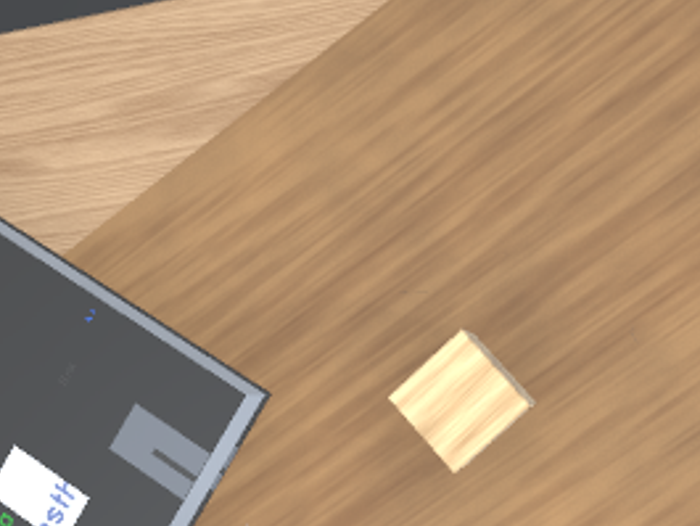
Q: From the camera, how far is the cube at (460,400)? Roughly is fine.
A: roughly 28 centimetres
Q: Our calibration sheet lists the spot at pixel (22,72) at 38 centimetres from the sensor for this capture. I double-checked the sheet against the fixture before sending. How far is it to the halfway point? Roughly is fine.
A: 19 centimetres
